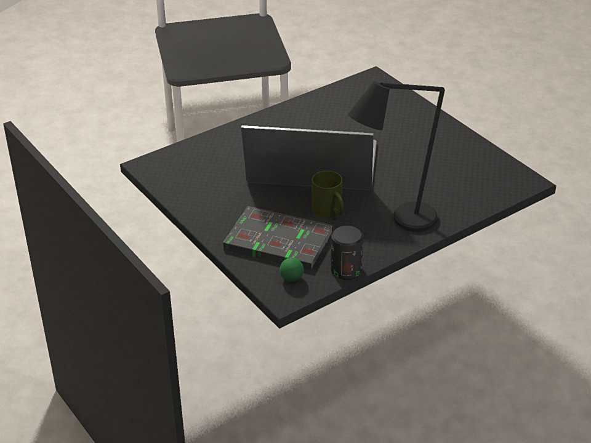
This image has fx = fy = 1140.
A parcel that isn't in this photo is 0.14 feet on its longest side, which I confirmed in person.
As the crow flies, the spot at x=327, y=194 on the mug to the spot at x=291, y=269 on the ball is 0.9 feet.
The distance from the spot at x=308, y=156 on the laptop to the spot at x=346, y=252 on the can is 1.2 feet.
